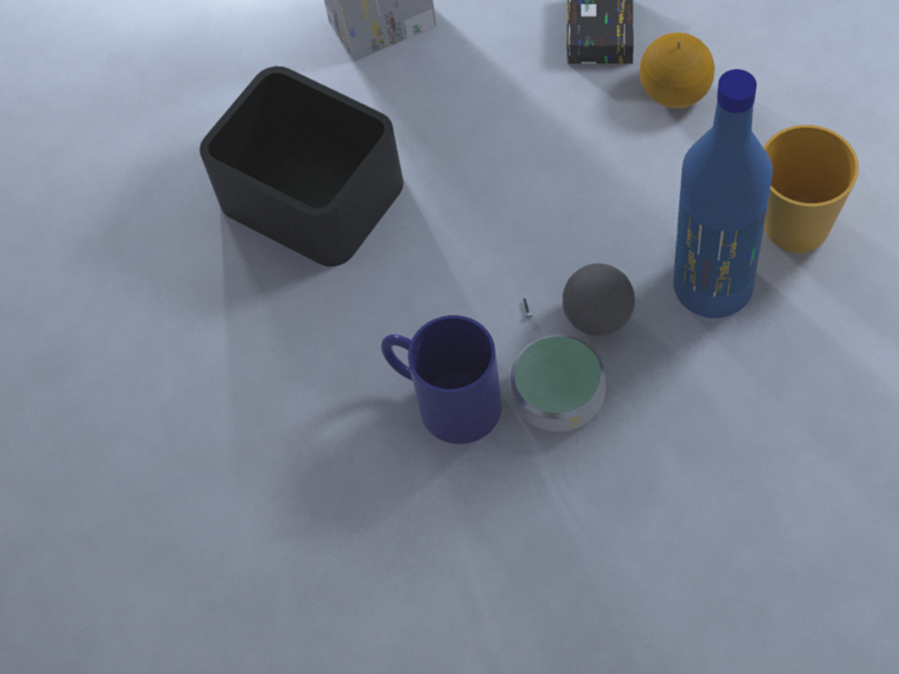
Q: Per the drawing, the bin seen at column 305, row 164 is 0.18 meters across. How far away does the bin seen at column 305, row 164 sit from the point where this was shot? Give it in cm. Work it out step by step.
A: Real size = 18.0 cm (as stated)
Opposite edges: (218, 120), (389, 208)
Size in pixels = √((389 - 218)² + (208 - 120)²) = 192 px
Focal length ≈ 1580 px
Depth = focal length · real size / size in pixels = 1580 · 18.0 / 192 = 148.1 cm
